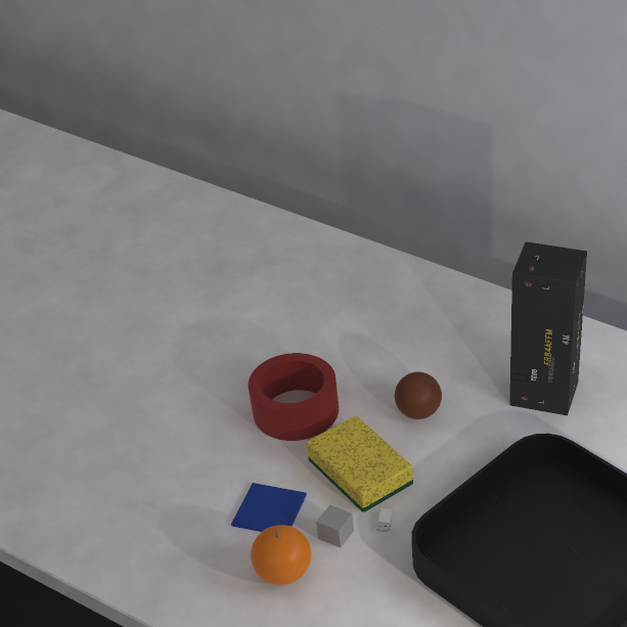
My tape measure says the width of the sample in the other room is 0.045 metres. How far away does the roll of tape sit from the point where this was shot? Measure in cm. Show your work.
Physical span ≈ 10.1 cm
Edges: (251, 404), (336, 389)
Span in the image = sqrt((336 - 251)^2 + (404 - 389)^2) = 86 px
Focal length ≈ 1290 px
Distance from the camera = focal length * physical span / span in the image = 1290 * 10.1 / 86 = 151.5 cm
